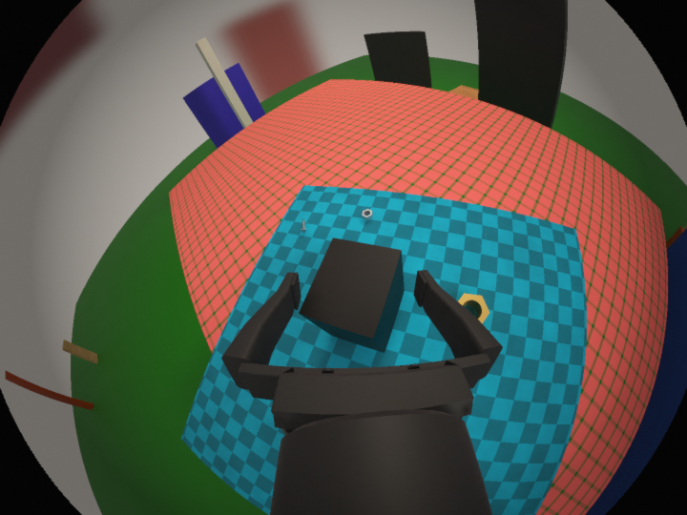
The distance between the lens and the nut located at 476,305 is 19.2 centimeters.
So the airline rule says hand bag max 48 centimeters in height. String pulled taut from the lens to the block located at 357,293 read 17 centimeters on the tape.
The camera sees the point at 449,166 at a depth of 33.4 centimeters.
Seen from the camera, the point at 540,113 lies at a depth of 72.8 centimeters.
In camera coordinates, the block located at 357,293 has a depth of 17 centimeters.
